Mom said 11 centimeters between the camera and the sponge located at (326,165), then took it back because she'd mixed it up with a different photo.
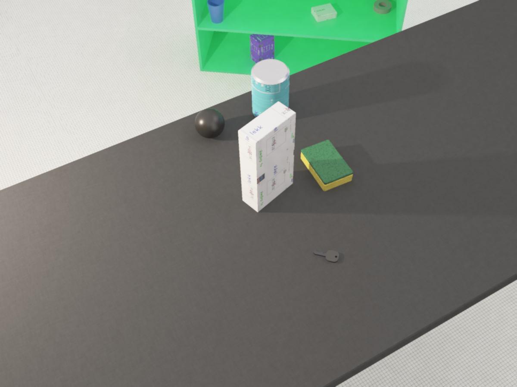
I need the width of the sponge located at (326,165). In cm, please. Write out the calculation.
Distance from the camera ≈ 111.3 cm
Endpoints: (312, 174), (340, 155)
Span in the image = √((340 − 312)² + (174 − 155)²) = 34 px
Focal length ≈ 600 px
Actual span = distance from the camera × span in the image ÷ focal length = 111.3 × 34 ÷ 600 = 6.3 cm
